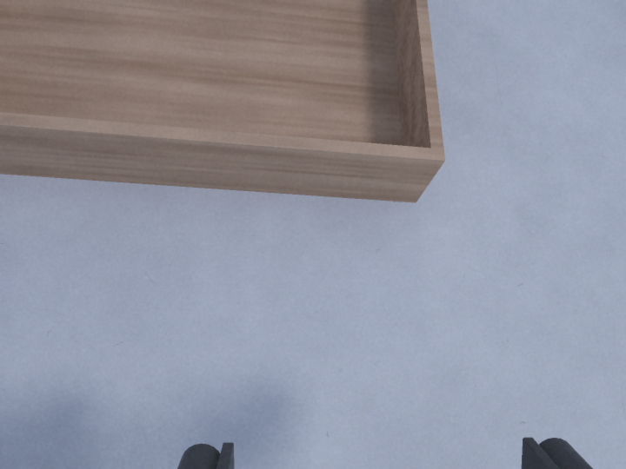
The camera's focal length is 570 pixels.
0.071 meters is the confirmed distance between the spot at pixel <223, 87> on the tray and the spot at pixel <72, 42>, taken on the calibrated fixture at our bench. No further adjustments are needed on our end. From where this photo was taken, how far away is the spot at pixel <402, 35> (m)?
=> About 0.273 meters
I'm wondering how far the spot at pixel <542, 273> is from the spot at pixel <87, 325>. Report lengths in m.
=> About 0.189 meters
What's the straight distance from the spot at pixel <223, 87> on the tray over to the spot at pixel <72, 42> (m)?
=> 0.071 meters
